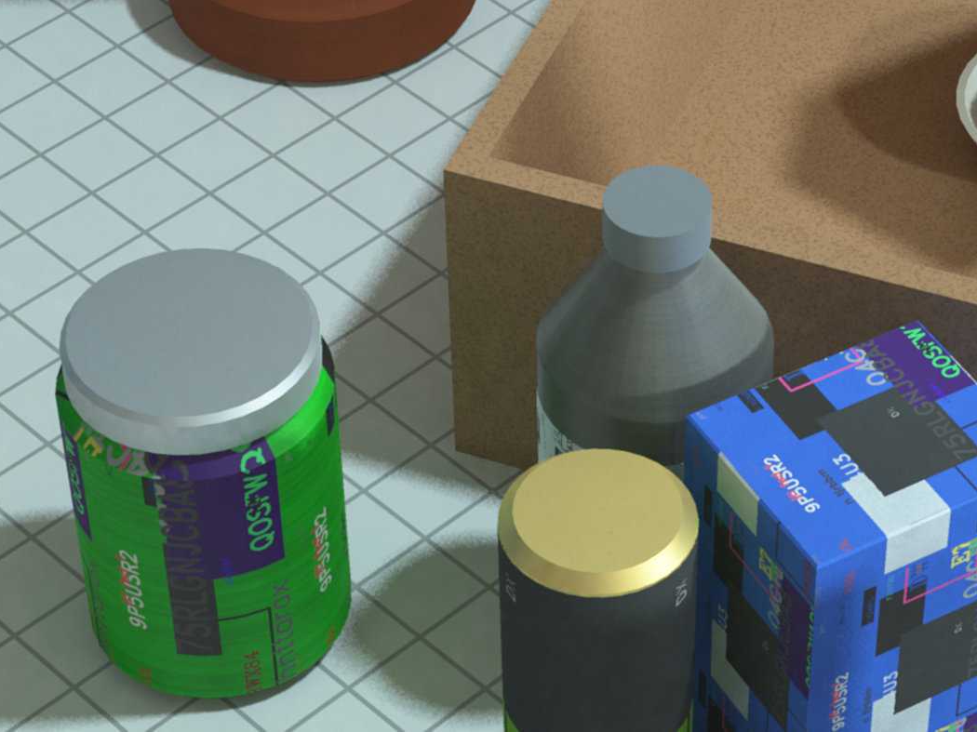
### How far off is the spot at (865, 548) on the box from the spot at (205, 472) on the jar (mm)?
192

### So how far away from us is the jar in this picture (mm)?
932

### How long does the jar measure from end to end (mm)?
135

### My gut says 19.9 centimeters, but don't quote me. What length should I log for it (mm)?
135

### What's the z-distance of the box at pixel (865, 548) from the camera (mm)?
869

